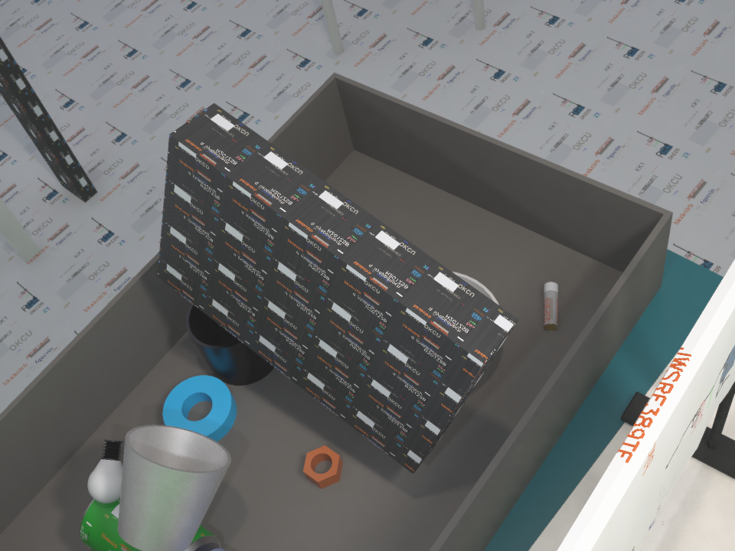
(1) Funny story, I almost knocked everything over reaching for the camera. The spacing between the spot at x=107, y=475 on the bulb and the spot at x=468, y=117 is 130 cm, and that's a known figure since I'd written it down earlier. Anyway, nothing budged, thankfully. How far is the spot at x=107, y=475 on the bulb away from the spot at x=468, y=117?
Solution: 130 cm.
